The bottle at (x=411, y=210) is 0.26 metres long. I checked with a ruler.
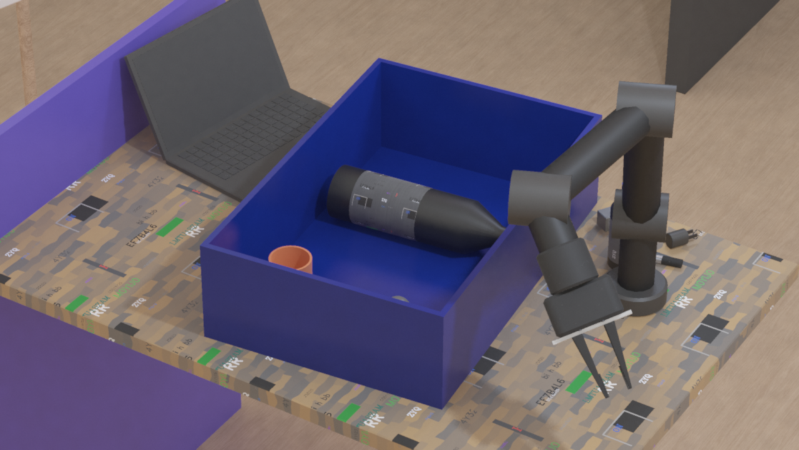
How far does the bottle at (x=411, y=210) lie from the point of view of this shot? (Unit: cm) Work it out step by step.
Physical size = 26.0 cm (as stated)
Opposite edges: (329, 187), (499, 235)
Size in pixels = sqrt((499 - 329)^2 + (235 - 187)^2) = 177 px
Focal length ≈ 2570 px
Distance = focal length * physical size / size in pixels = 2570 * 26.0 / 177 = 377.5 cm
